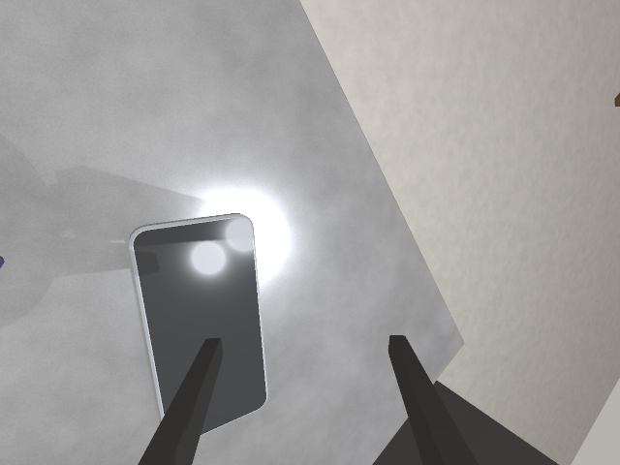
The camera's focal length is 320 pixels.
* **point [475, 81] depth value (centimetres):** 142.4
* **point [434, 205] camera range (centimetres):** 144.5
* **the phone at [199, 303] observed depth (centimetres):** 19.3
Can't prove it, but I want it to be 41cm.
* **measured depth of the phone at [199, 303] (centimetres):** 19.3
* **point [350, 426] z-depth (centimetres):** 29.6
